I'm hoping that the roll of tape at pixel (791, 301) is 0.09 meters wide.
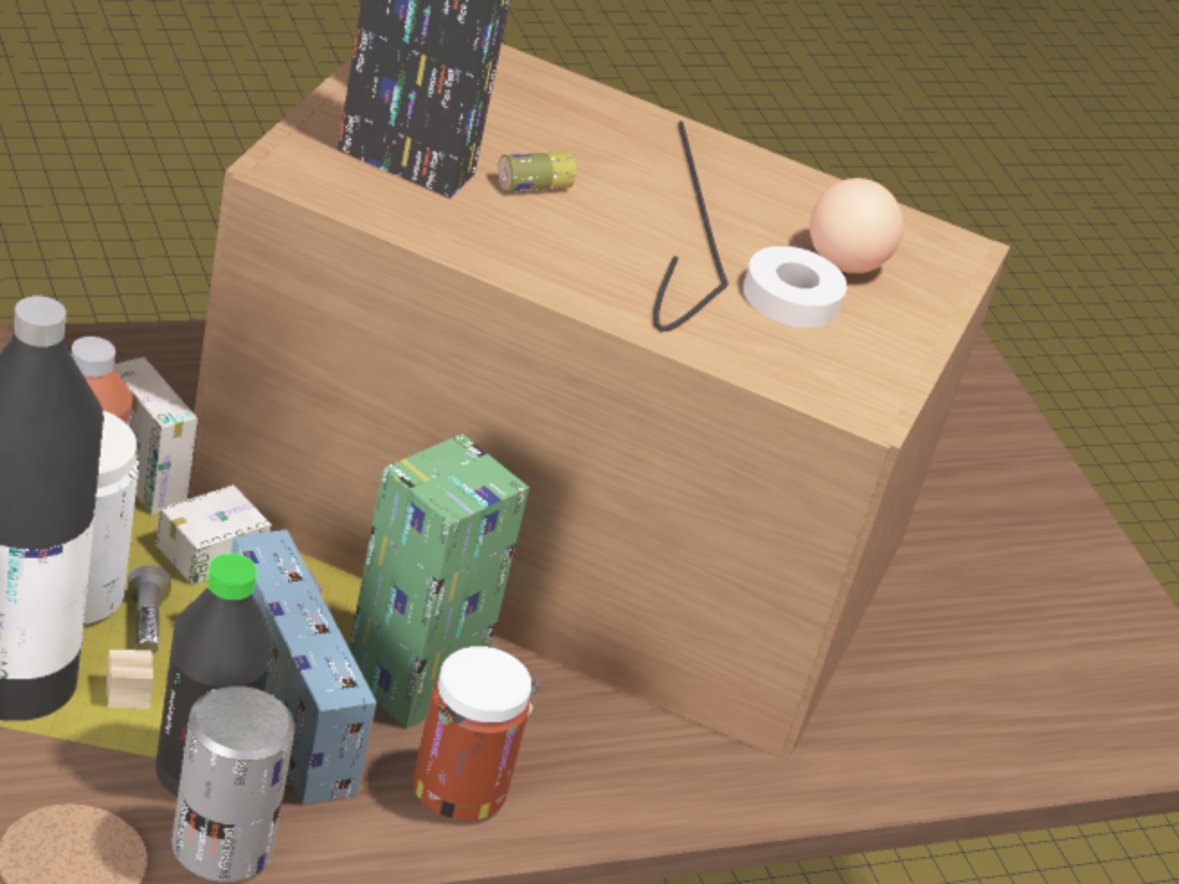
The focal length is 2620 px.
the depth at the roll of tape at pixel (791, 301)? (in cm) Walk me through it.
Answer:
Actual span: about 6.9 cm
Opposite edges: (747, 271), (841, 302)
Apparent span = sqrt((841 - 747)^2 + (302 - 271)^2) = 99 px
Depth = focal length * actual span / apparent span = 2620 * 6.9 / 99 = 182.6 cm
